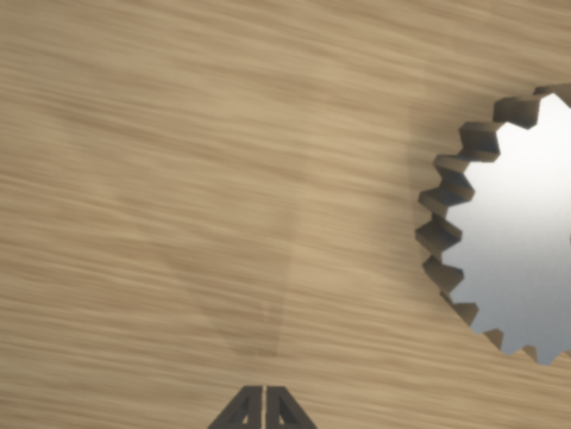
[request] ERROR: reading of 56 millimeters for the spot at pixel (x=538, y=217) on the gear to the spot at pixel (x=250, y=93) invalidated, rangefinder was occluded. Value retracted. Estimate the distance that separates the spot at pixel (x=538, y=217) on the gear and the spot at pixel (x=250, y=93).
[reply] About 57 millimeters, straight-line.
